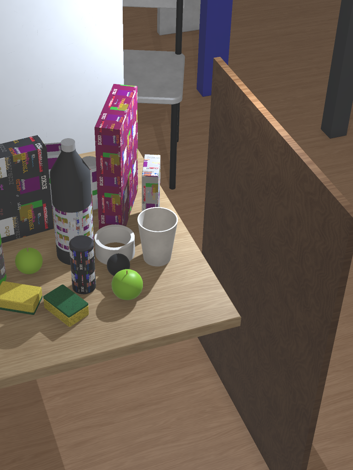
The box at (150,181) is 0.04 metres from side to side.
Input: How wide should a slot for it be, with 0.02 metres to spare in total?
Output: 0.06 metres.
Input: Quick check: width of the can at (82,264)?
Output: 0.05 metres.
